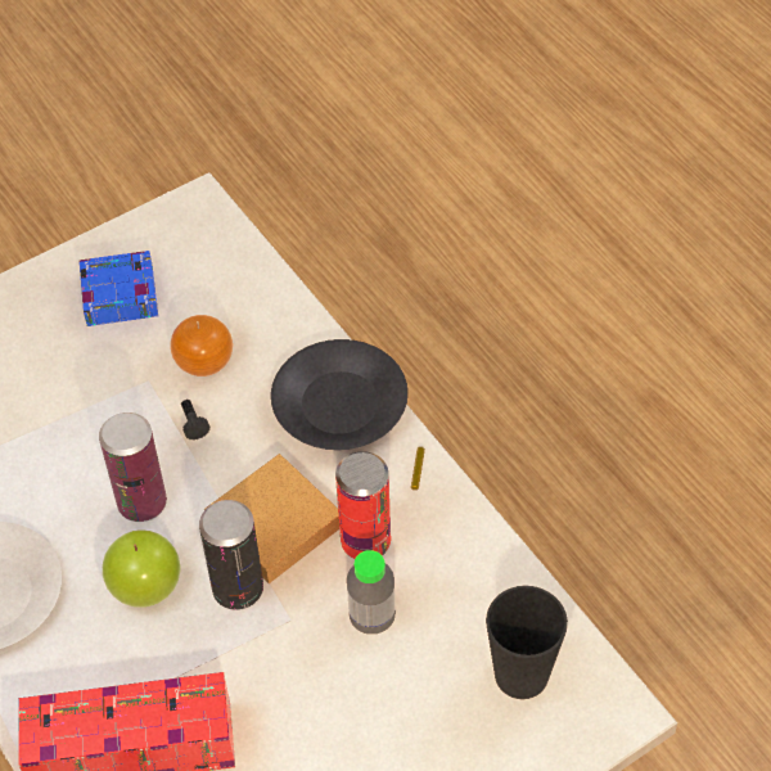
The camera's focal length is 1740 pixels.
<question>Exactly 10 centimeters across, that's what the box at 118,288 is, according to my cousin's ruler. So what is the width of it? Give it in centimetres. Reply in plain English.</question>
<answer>Using the given value, 10 centimeters.</answer>
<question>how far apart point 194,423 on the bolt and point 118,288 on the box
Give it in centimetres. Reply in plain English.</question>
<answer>26 centimeters</answer>
